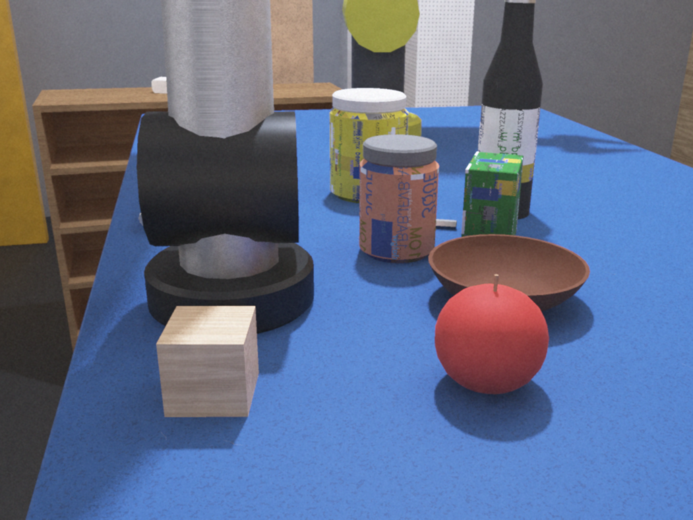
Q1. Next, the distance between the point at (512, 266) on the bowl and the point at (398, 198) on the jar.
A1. ~111 mm

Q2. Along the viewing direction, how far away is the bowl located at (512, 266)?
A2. ~585 mm

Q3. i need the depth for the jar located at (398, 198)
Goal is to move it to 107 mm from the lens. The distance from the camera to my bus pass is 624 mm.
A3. ~590 mm

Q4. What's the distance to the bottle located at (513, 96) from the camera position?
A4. ~681 mm

